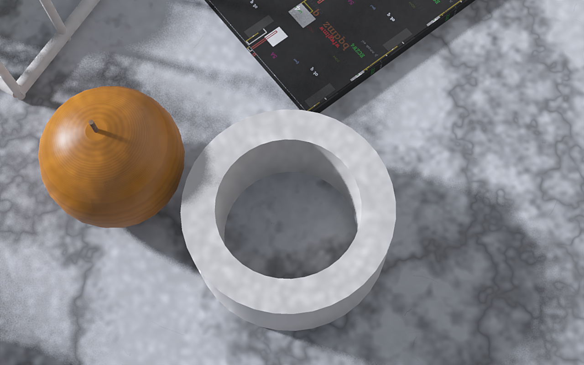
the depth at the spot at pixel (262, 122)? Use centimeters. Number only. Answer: 43.2
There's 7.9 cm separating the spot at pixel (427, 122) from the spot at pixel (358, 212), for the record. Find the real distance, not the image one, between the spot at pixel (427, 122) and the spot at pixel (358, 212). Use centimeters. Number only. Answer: 7.9
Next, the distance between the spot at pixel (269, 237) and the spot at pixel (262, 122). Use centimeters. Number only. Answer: 6.7
